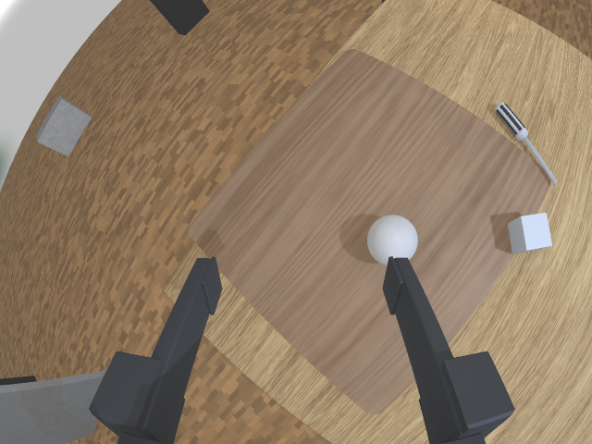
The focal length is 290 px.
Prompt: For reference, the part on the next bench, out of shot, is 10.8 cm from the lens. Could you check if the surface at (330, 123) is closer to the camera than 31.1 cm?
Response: No

